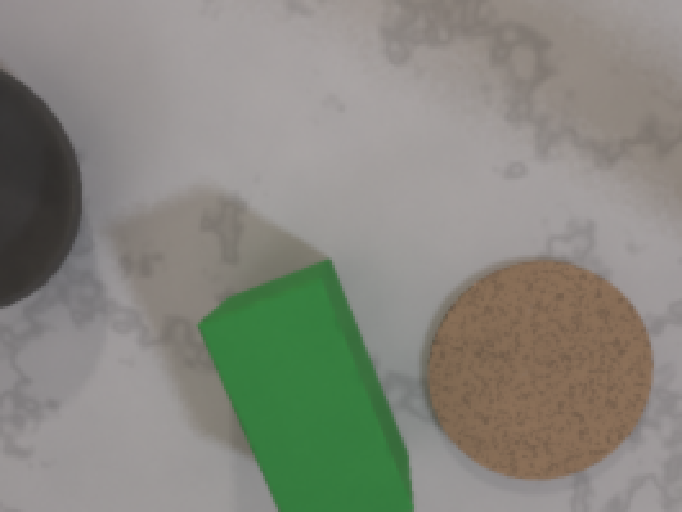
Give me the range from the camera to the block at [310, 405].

25.5 centimeters

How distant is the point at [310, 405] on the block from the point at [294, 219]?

8.3 centimeters

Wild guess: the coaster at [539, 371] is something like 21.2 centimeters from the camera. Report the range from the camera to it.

30.4 centimeters

